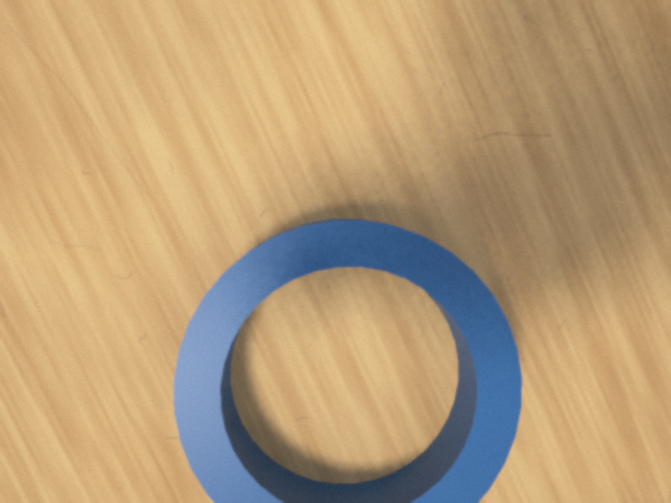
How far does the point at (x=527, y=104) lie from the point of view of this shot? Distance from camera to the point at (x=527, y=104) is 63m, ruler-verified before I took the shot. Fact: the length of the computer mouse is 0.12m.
63m can't be right. It looks like about 0.206m.
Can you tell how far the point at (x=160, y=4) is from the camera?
0.199m
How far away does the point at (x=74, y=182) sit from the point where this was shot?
0.202m
